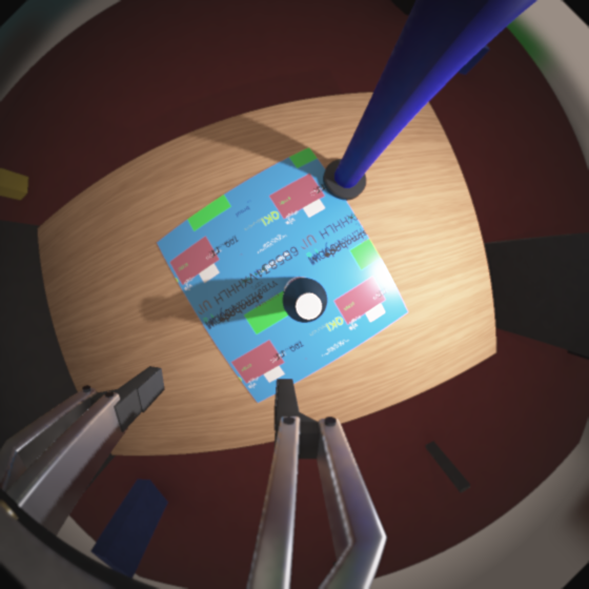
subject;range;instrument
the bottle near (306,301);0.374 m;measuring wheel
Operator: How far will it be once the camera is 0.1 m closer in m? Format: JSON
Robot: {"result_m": 0.274}
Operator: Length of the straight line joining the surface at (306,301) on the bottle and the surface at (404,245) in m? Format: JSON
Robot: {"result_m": 0.42}
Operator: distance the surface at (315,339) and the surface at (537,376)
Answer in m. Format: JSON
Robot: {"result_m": 3.368}
